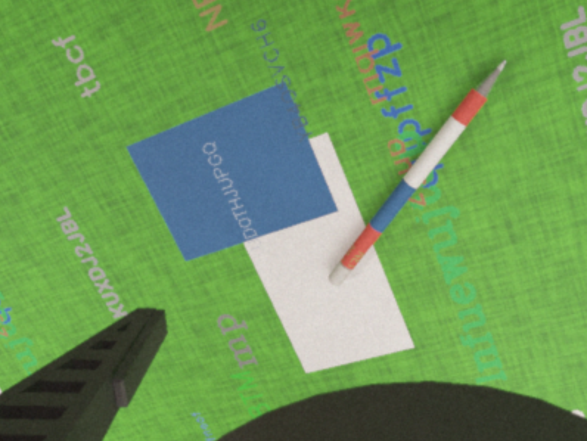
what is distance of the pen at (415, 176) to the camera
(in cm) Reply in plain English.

The depth at the pen at (415, 176) is 21.4 centimeters.

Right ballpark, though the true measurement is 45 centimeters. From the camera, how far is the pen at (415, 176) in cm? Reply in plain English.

Along the camera's viewing axis, the pen at (415, 176) is 45 centimeters out.

